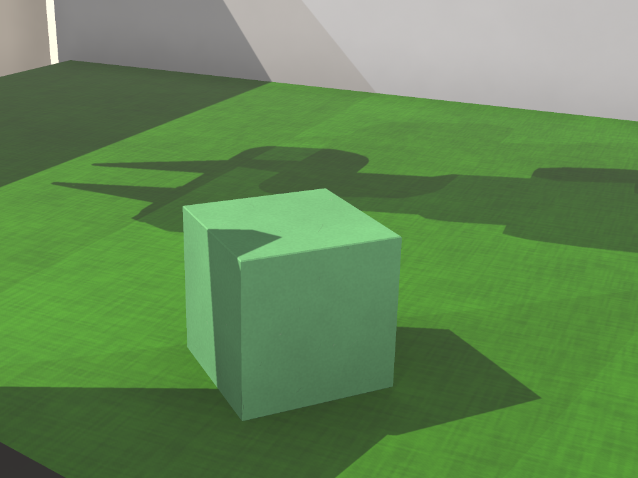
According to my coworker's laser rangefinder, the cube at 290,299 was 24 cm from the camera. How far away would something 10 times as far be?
240 cm
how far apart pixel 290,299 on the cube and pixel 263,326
~1 cm
